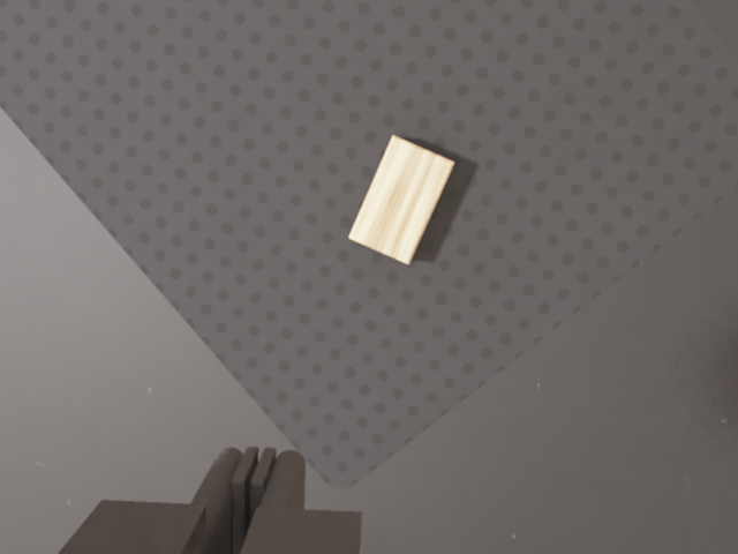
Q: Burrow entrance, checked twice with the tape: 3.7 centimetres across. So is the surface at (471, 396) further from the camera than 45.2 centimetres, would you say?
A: no
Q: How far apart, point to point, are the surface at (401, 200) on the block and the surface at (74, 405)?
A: Roughly 21.8 centimetres in a straight line.
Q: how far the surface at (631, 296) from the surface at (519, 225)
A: The distance is about 6.9 centimetres.
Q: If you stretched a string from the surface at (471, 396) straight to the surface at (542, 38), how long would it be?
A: Around 18.9 centimetres, point to point.
